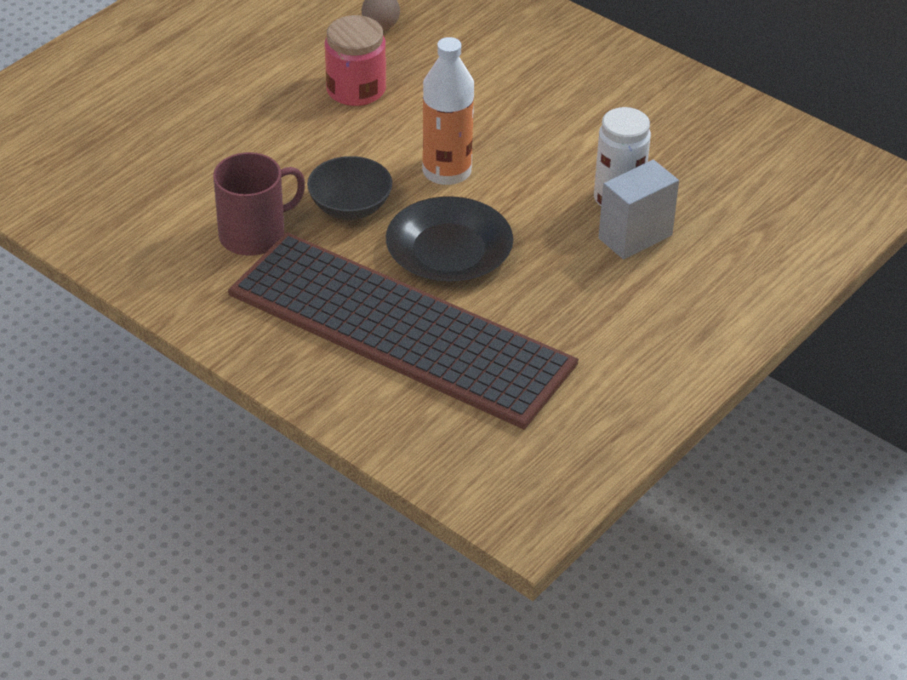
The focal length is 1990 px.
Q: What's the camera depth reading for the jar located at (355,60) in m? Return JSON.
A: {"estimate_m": 2.74}
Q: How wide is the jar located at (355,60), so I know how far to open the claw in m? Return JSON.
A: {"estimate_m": 0.08}
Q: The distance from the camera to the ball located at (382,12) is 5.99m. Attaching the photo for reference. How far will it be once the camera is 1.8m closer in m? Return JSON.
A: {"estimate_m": 4.19}
